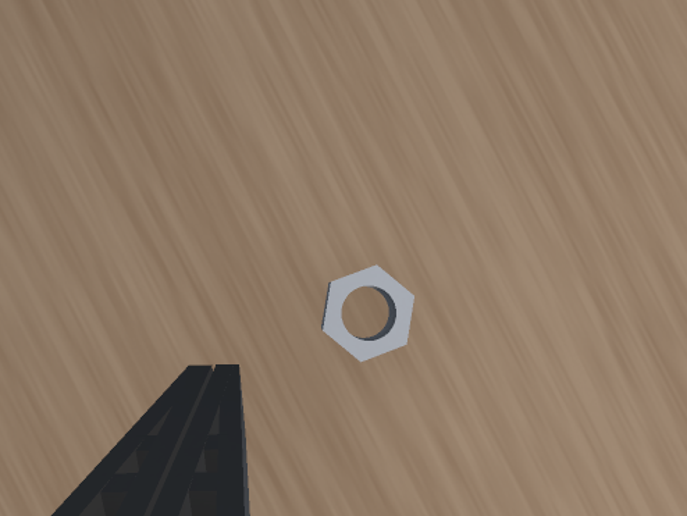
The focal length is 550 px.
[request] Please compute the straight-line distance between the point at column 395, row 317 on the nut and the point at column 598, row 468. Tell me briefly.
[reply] ~5.4 centimetres
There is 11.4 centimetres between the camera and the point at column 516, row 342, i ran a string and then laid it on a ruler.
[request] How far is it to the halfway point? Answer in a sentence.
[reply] It works out to 5.7 centimetres.
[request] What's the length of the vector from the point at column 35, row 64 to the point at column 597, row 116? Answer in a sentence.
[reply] It comes to 11.6 centimetres.
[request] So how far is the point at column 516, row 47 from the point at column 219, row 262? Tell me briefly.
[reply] Straight line: 7.7 centimetres.
